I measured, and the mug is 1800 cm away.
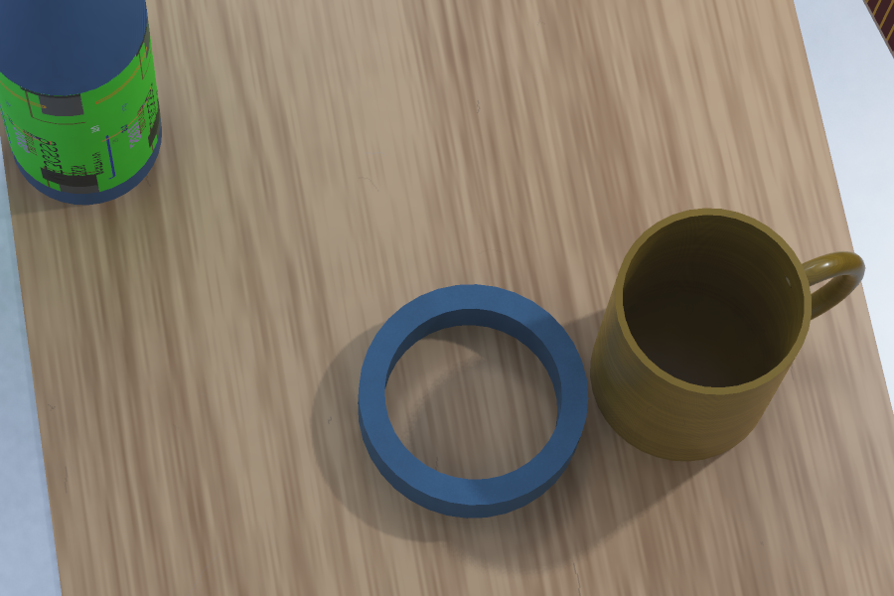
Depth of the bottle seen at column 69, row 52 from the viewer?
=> Around 111.1 cm.
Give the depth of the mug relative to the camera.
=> 1800 cm can't be right. It looks like about 123.4 cm.
